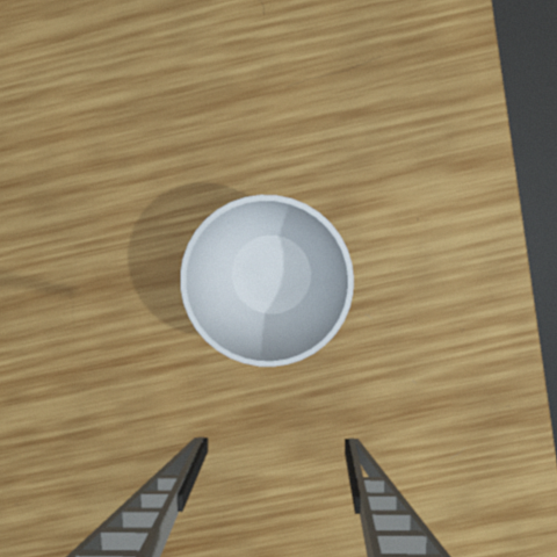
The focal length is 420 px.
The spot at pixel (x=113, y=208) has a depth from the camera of 28.5 centimeters.
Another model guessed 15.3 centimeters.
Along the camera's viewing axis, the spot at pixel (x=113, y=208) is 28.5 centimeters out.
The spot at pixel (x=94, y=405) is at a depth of 30.4 centimeters.
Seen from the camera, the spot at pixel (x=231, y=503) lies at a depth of 30.9 centimeters.
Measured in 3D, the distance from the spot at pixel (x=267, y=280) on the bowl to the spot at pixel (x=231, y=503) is 16.7 centimeters.
